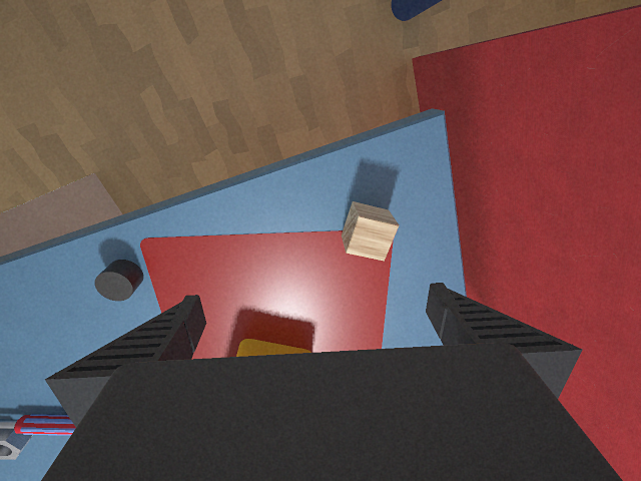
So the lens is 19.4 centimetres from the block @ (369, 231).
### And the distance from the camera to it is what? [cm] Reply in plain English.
It's 19.4 centimetres, as stated.

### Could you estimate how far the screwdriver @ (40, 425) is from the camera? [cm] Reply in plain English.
The depth is 28.3 centimetres.

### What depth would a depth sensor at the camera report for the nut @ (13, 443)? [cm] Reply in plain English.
Depth: 28.9 centimetres.

